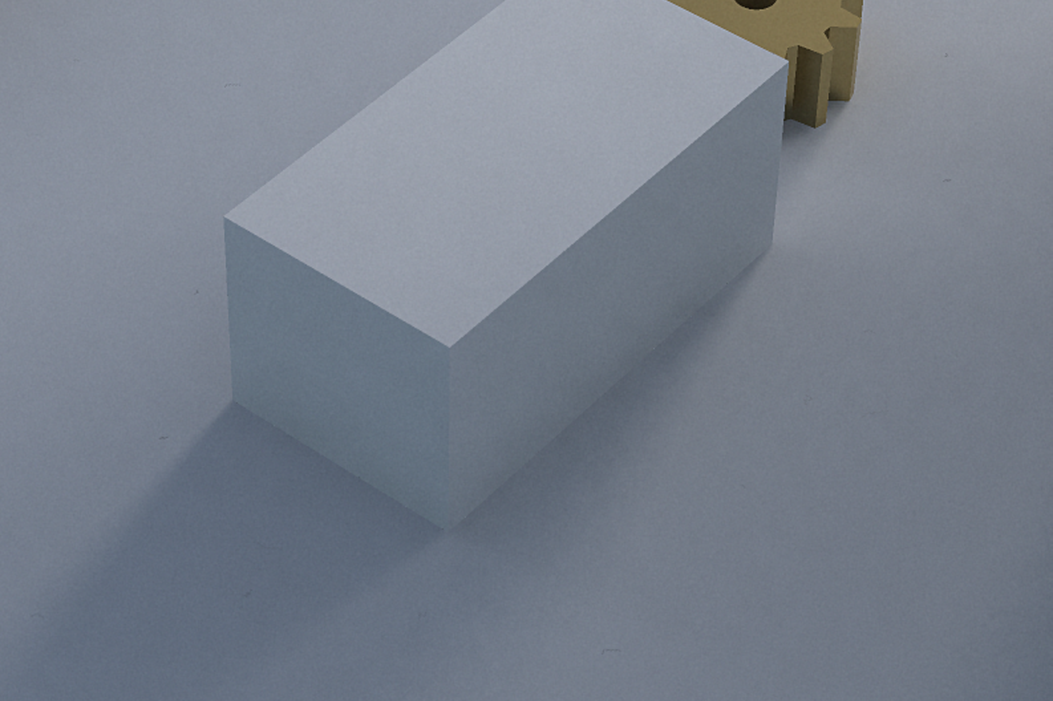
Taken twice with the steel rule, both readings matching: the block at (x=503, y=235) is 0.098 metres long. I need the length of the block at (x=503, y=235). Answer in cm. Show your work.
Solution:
True size ≈ 9.8 cm (given)
There's nothing to calculate: the length is 9.8 cm.
